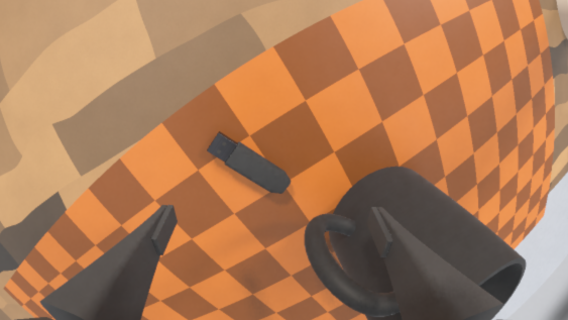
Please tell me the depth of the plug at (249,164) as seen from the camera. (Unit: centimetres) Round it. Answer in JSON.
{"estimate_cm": 14}
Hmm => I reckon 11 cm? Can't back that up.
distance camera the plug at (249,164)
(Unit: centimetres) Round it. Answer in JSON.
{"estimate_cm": 14}
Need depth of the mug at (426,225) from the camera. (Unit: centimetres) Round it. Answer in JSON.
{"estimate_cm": 10}
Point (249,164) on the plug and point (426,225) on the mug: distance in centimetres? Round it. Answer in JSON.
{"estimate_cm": 10}
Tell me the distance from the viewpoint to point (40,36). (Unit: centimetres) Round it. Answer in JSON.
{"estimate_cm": 9}
